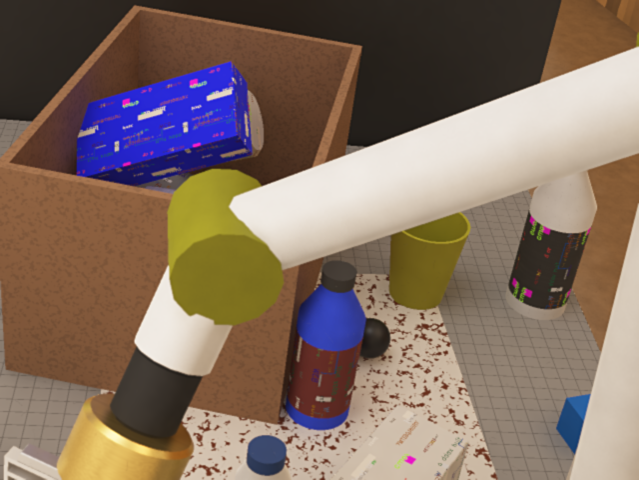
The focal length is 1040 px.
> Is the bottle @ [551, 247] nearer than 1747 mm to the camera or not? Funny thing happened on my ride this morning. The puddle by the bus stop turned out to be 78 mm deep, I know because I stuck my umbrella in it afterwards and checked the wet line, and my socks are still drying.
yes
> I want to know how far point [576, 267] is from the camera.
around 1121 mm
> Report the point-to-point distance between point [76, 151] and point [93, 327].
around 198 mm
